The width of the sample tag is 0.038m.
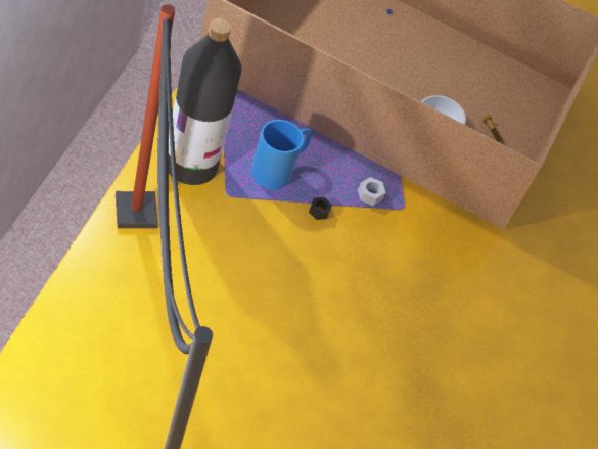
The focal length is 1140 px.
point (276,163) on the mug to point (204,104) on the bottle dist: 0.18m
